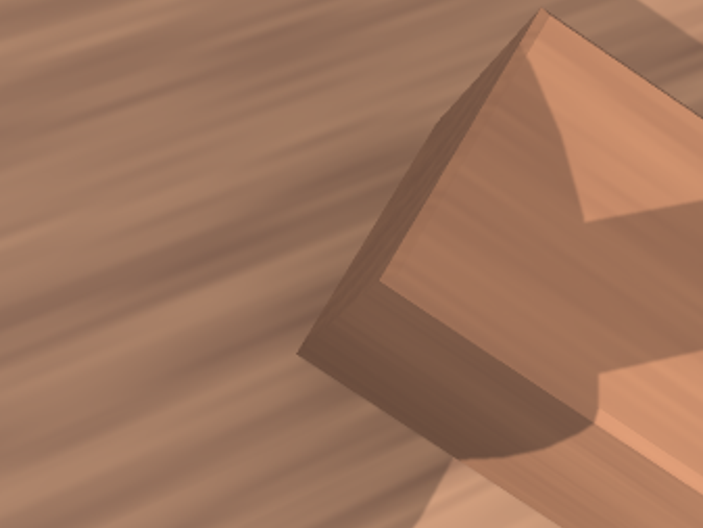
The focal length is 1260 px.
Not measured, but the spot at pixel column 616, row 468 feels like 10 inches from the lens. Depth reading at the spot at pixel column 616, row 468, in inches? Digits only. 6.8
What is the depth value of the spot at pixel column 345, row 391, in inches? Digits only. 8
